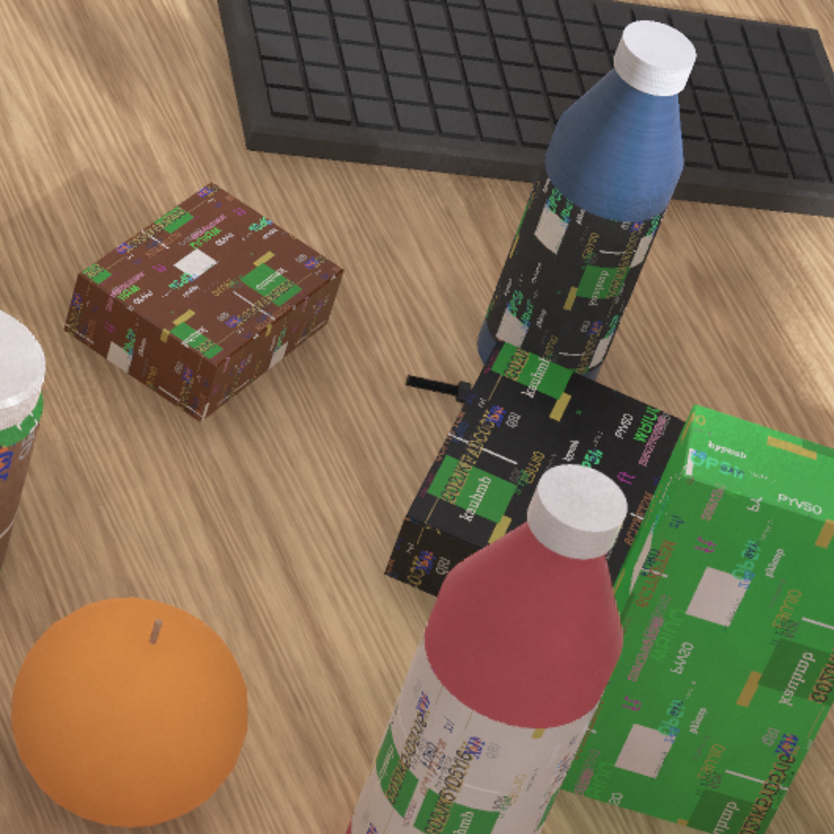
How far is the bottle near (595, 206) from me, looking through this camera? around 1.32 m
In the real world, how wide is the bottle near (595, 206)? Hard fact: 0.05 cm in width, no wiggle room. About 0.05 m, going by the photo. Is 0.05 cm a typo?
